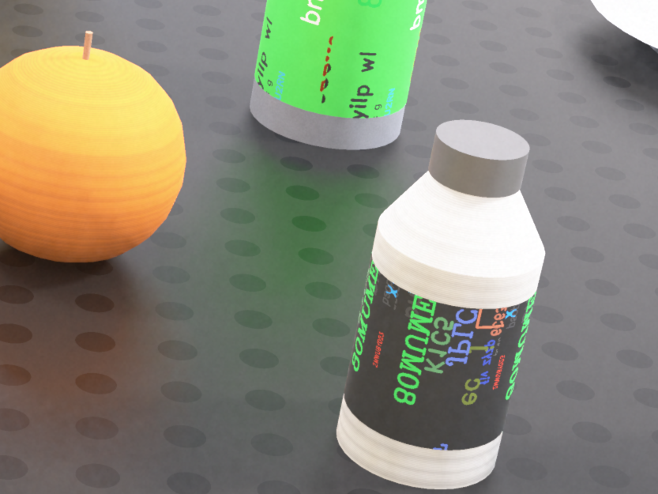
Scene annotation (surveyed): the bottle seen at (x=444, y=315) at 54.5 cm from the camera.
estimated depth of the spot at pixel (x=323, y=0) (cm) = 73.1
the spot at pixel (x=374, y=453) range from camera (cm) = 56.6
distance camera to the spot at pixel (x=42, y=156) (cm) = 60.8
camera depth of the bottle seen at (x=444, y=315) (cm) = 54.5
